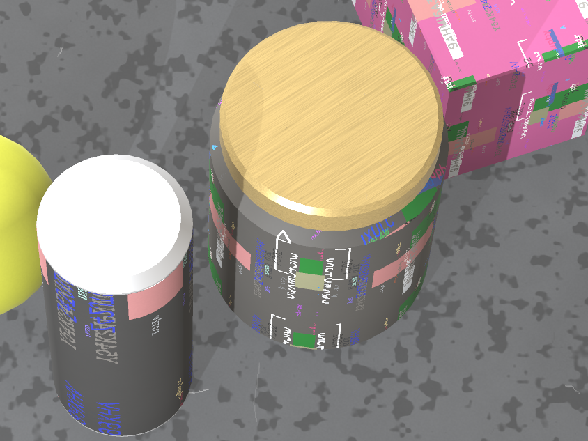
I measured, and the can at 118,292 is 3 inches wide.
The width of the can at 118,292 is 3 inches.
